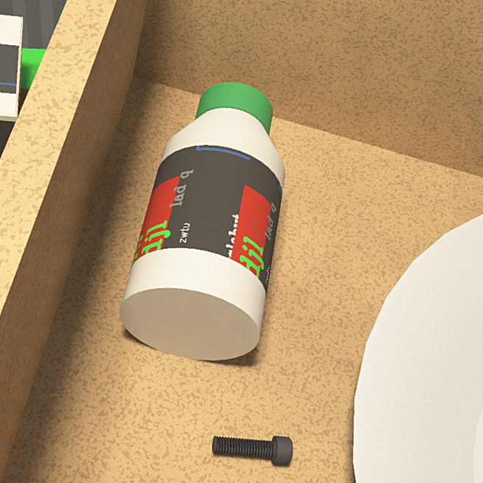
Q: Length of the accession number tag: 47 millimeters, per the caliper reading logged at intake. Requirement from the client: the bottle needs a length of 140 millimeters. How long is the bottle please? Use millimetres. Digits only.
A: 106
